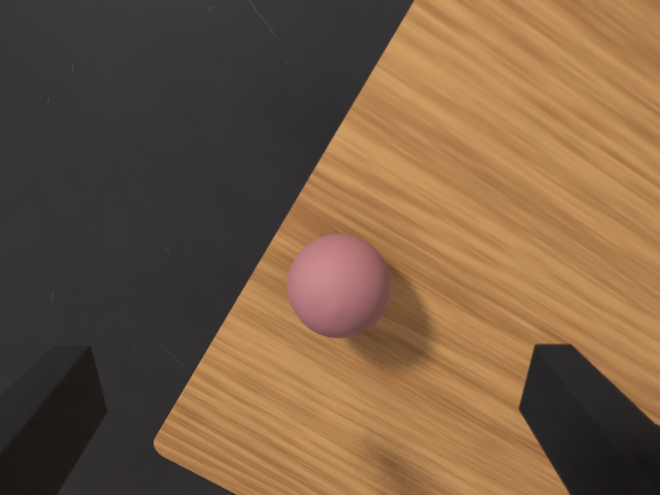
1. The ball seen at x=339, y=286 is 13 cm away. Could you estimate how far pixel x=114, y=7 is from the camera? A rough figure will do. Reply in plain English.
14 cm from the camera.
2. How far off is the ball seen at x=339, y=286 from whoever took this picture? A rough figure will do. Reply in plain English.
13 cm.
